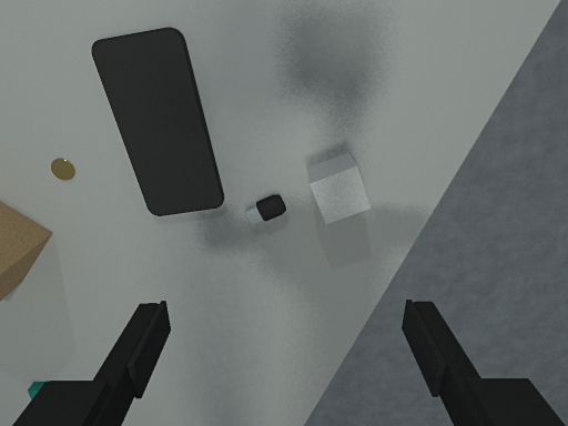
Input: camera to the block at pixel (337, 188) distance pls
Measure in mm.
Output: 279 mm
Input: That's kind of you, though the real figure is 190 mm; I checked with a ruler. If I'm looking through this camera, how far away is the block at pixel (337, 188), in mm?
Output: 190 mm
